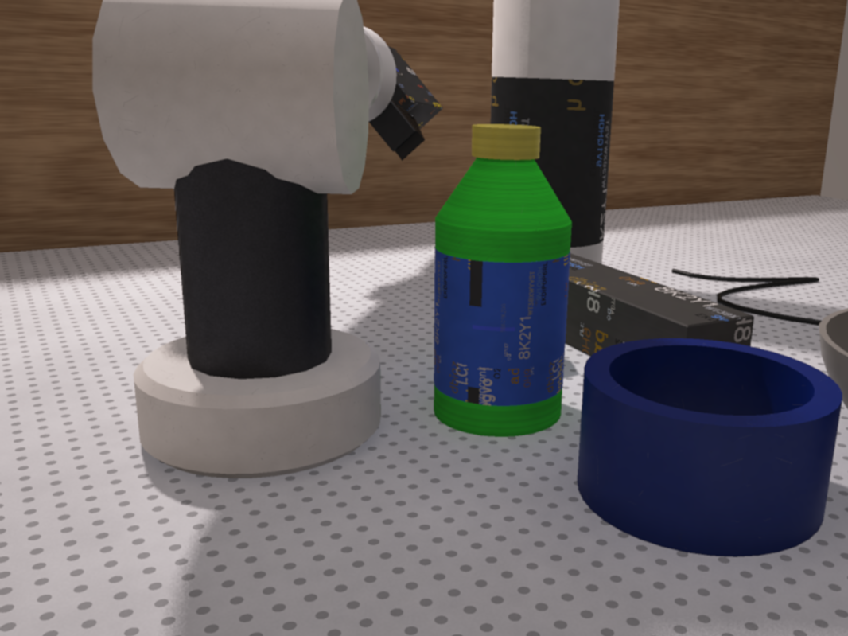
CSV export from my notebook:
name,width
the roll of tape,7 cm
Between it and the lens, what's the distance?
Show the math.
True size ≈ 7.0 cm (your figure)
Edge pixels: (580, 429), (831, 465)
Size in pixels = √((831 - 580)² + (465 - 429)²) = 254 px
Focal length ≈ 820 px
Depth = focal length × true size / size in pixels = 820 × 7.0 / 254 = 22.6 cm
